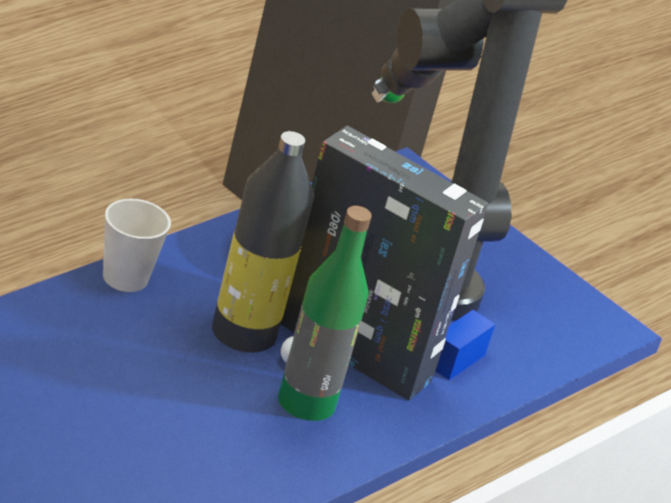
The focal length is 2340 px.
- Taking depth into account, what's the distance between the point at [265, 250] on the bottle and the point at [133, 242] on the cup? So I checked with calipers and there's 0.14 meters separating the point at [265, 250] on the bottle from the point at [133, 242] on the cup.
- 0.14 meters
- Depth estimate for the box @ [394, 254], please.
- about 2.15 meters
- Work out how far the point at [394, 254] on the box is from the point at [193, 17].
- about 1.86 meters
